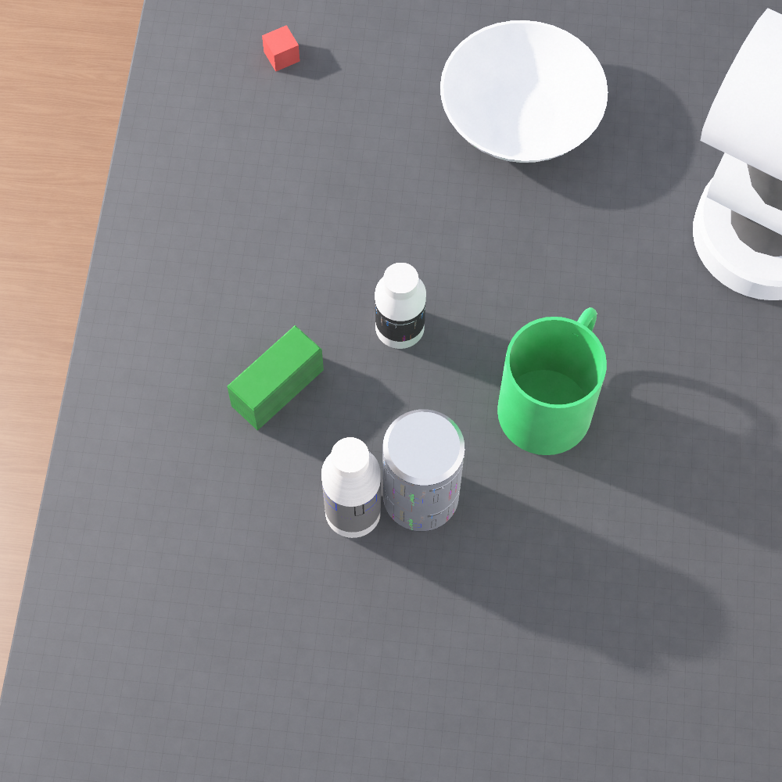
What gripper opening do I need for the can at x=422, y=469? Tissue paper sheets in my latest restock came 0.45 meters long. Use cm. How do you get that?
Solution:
Depth: about 128.0 cm
Edges: (383, 470), (461, 470)
Size in pixels = 461 - 383 = 78 px
Focal length: about 1590 px
Real size = depth * size in pixels / focal length = 128.0 * 78 / 1590 = 6.3 cm
